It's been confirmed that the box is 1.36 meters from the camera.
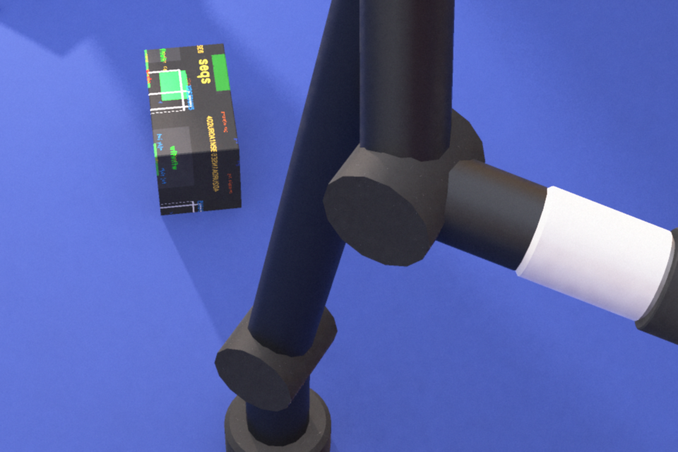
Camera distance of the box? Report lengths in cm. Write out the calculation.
Distance = 136.0 cm (from the question)
So the depth is 136.0 cm.
